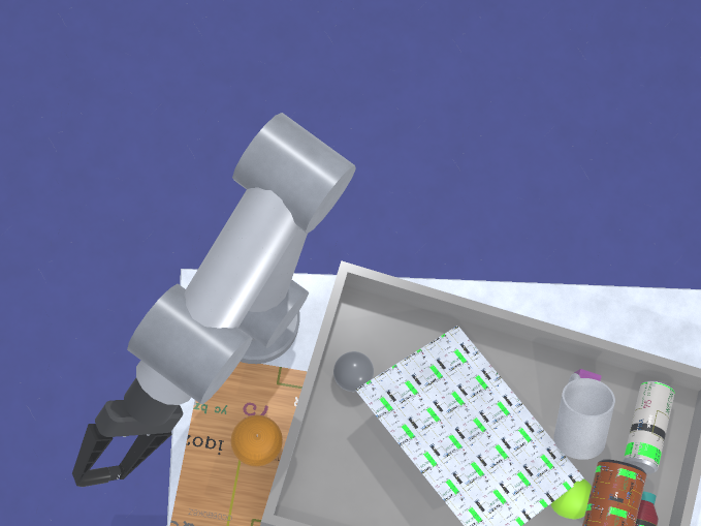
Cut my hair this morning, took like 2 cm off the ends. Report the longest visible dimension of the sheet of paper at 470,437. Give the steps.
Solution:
Depth ~ 229.8 cm
Opposite edges: (408, 357), (534, 515)
Span in the image = sqrt((534 - 408)**2 + (515 - 357)**2) = 202 px
Focal length ~ 1580 px
True span = depth * span in the image / focal length = 229.8 * 202 / 1580 = 29.4 cm
